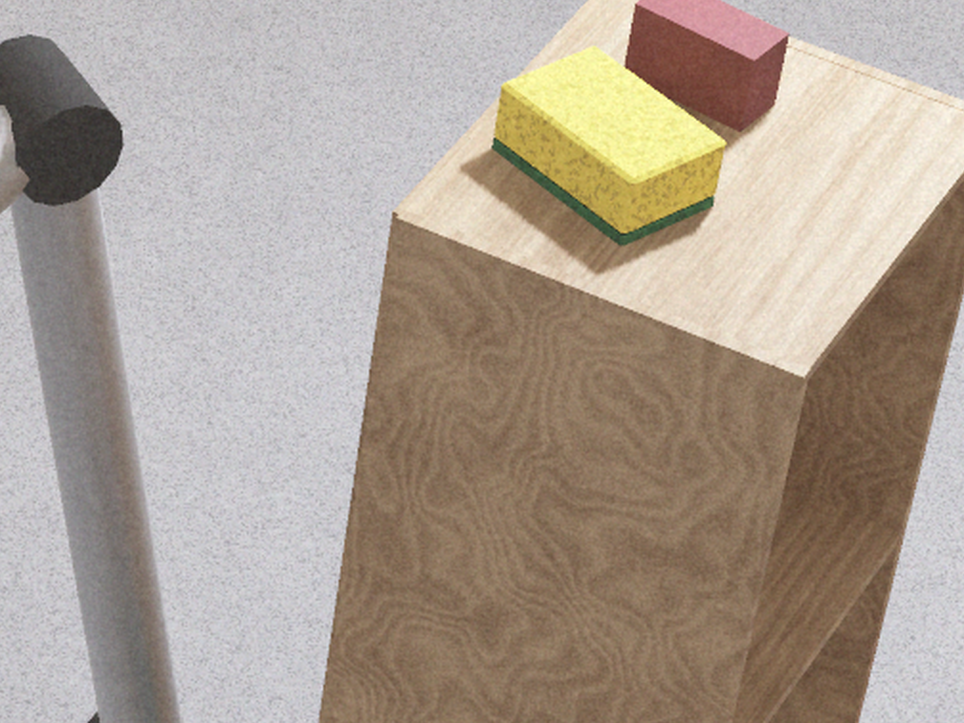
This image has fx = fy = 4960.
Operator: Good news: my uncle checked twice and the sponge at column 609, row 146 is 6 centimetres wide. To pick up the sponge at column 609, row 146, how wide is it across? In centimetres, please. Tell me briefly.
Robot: 6 centimetres wide.
